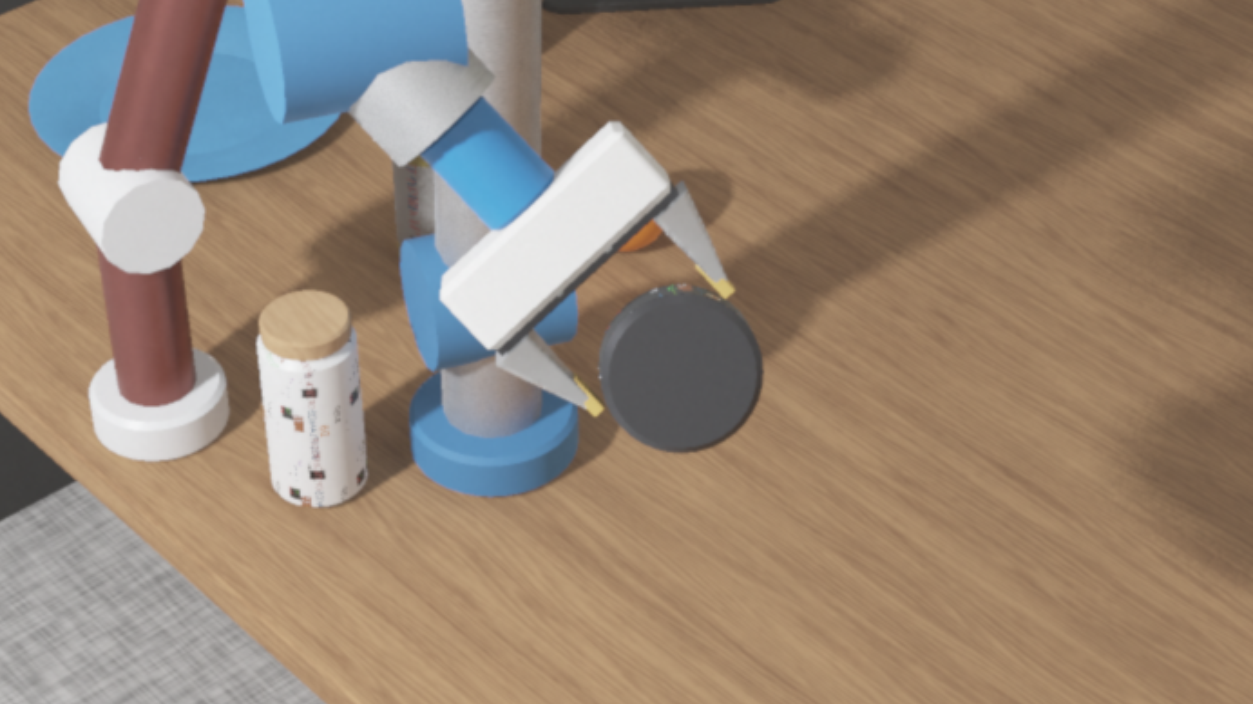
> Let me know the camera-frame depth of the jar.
Roughly 1.78 m from the viewpoint.
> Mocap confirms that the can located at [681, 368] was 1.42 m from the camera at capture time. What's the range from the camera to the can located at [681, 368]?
Using the given value, 1.42 m.
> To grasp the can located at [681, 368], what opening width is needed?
0.09 m wide.
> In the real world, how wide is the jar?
0.06 m wide.
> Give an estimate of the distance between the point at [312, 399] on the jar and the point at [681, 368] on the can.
It comes to 0.43 m.
